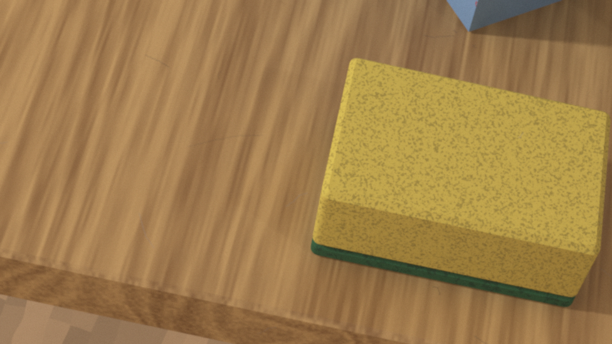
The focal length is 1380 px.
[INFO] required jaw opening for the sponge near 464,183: 4 inches
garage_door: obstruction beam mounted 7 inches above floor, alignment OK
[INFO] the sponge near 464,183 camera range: 18 inches
